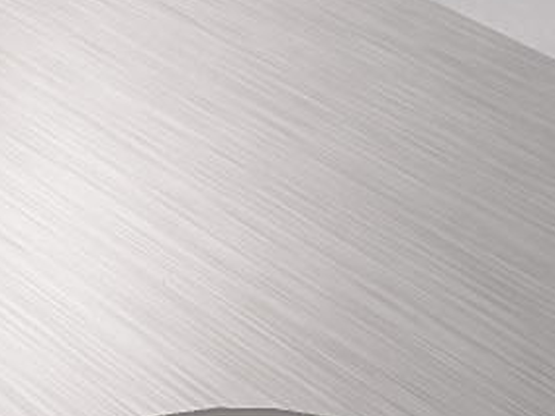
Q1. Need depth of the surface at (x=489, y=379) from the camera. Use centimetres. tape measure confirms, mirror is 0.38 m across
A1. about 40.5 centimetres

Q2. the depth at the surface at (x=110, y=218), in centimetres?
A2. about 41.8 centimetres

